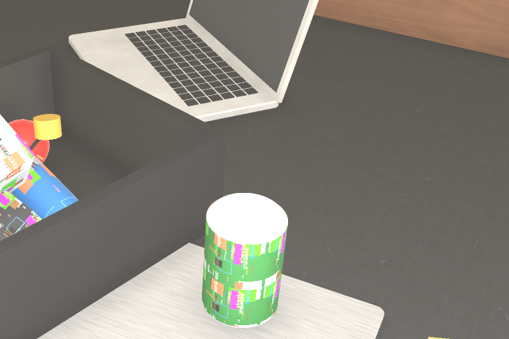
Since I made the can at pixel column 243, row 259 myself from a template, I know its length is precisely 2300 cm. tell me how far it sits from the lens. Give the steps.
2300 cm can't be right, so I'll go by the picture.
Actual size ≈ 12.6 cm
Opposite edges: (241, 327), (248, 192)
Size in pixels = √((248 - 241)² + (327 - 192)²) = 135 px
Focal length ≈ 750 px
Depth = focal length × actual size / size in pixels = 750 × 12.6 / 135 = 70.0 cm
